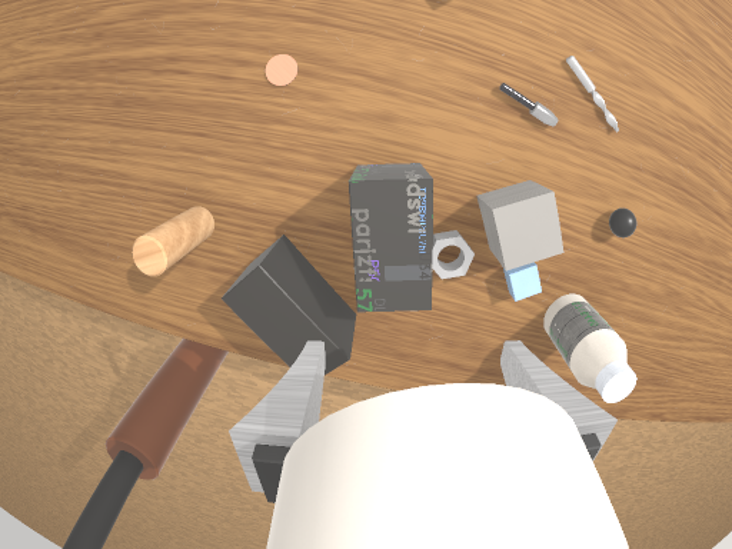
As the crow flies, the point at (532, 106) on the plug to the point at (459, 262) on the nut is 5.3 inches.
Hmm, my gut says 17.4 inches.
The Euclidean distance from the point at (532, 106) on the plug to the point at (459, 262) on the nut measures 5.3 inches.
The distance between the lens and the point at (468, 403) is 2.7 inches.
